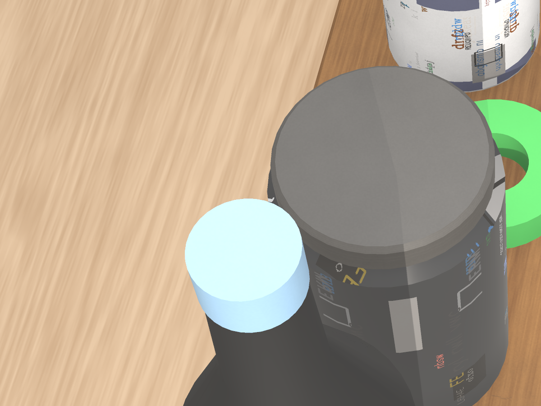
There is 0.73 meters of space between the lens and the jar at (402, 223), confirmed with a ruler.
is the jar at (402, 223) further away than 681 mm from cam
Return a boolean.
true

